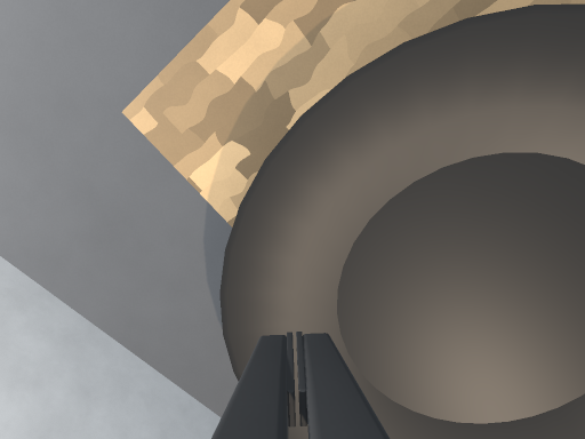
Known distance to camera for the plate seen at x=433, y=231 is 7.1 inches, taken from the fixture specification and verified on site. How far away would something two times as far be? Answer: Going by the figure you gave, it's 14.2 inches.
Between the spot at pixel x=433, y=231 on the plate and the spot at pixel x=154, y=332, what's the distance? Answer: I get 5.5 inches.
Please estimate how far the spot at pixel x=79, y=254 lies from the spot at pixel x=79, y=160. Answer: 1.8 inches
